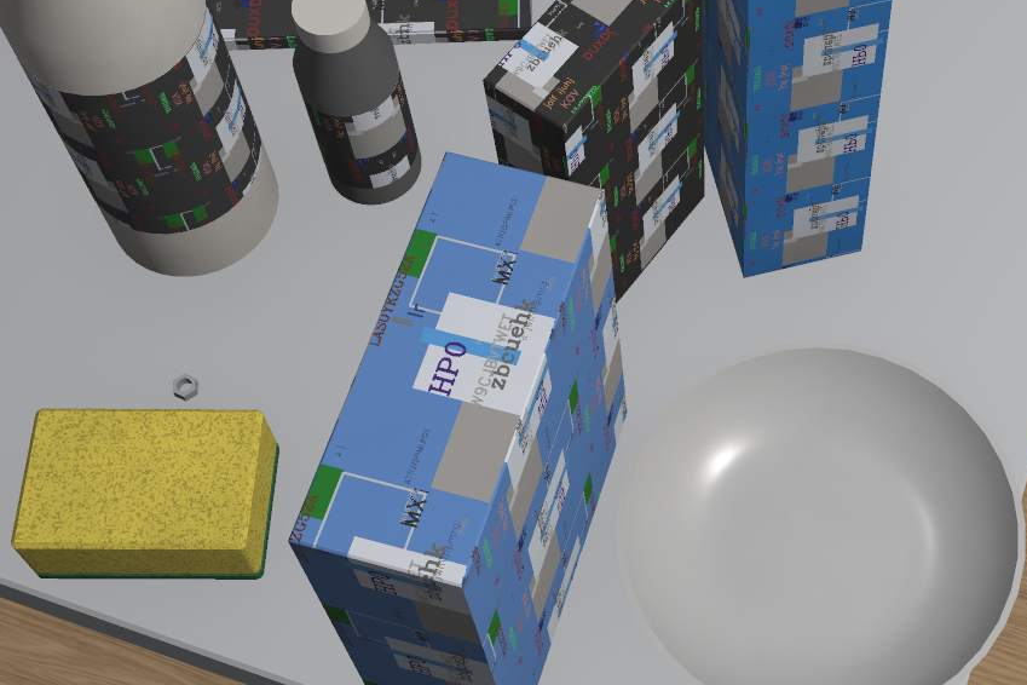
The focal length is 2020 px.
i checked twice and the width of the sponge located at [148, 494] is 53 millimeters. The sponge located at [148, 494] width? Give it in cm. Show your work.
Real span: about 5.3 cm (given)
So the width is 5.3 cm.
